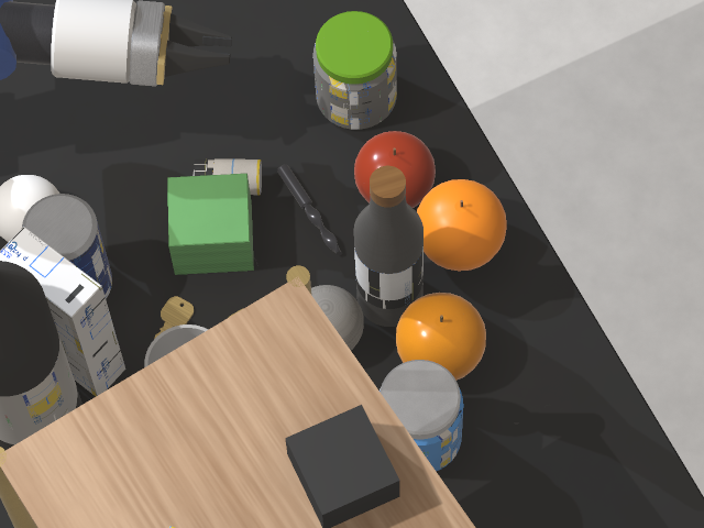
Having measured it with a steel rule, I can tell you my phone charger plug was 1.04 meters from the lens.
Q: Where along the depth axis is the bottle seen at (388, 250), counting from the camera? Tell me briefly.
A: 2.01 meters.
